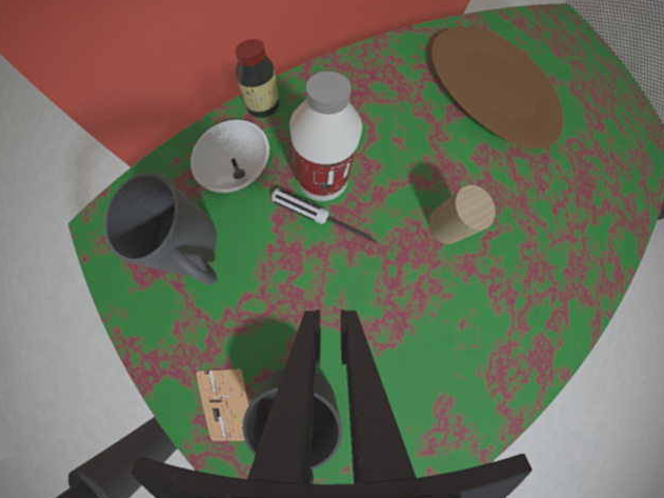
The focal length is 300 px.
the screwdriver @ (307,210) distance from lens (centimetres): 30.5
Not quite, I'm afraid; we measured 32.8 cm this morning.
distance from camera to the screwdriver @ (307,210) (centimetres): 32.8
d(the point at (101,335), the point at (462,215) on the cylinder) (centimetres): 137.3
